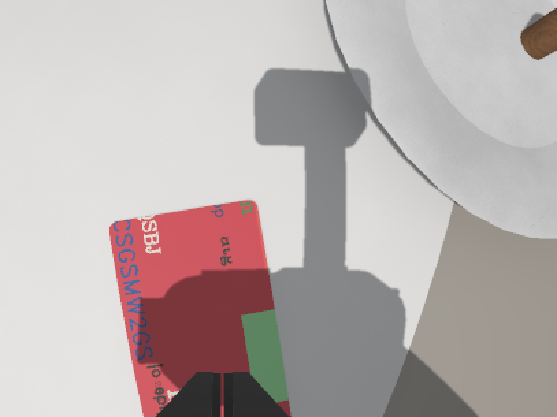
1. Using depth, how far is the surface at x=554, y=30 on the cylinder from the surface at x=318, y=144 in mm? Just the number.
126
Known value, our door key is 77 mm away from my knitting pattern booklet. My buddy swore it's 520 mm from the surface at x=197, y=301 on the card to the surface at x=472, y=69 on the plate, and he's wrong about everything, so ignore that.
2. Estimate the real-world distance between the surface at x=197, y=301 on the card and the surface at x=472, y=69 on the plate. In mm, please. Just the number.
153
